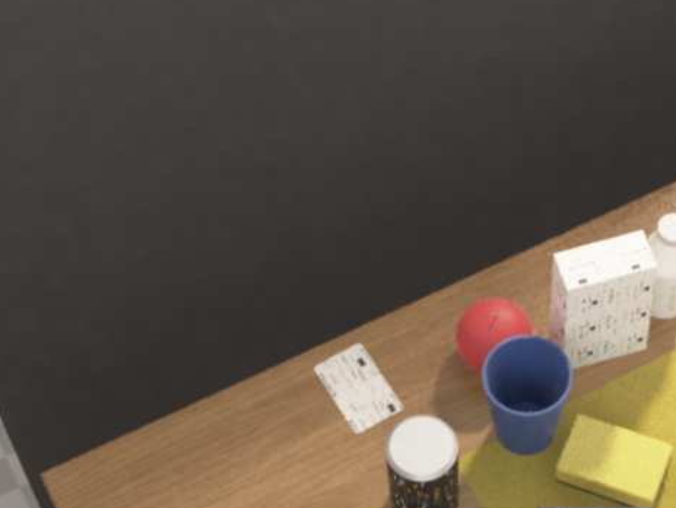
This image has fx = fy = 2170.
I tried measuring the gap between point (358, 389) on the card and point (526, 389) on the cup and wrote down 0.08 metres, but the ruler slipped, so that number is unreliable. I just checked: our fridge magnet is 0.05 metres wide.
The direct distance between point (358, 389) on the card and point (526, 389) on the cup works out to 0.17 metres.
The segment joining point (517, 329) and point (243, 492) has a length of 0.31 metres.
